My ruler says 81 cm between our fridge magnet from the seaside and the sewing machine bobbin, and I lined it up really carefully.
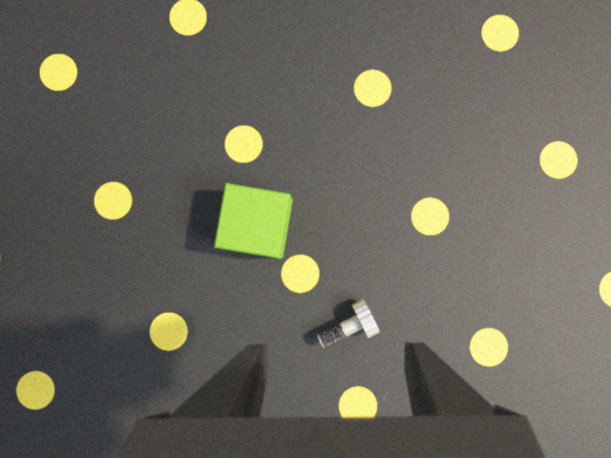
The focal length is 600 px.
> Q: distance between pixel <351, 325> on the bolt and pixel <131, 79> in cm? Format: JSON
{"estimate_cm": 14}
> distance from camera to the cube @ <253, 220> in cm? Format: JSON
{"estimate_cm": 22}
